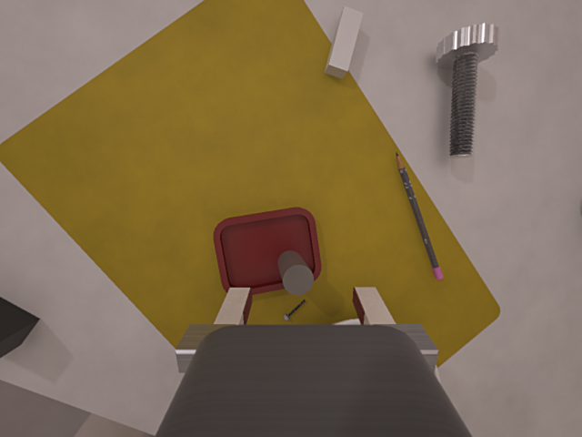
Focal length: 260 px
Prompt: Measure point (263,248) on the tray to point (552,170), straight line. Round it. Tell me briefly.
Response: Straight-line distance, point (263,248) on the tray to point (552,170): 13 inches.

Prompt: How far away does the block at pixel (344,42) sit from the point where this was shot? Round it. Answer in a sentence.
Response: The depth of the block at pixel (344,42) is 9 inches.

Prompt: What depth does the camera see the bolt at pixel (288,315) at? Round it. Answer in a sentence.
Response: The depth of the bolt at pixel (288,315) is 10 inches.

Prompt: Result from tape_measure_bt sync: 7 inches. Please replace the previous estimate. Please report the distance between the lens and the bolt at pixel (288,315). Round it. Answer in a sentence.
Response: The bolt at pixel (288,315) has a depth from the camera of 7 inches.

